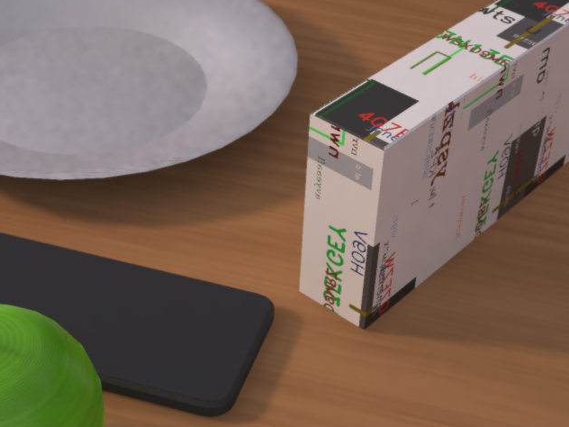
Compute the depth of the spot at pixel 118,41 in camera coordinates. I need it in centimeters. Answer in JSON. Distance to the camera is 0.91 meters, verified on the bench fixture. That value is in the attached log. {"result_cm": 91}
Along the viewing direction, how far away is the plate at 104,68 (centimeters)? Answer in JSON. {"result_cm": 87.8}
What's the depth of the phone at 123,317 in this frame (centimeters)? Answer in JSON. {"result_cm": 65.5}
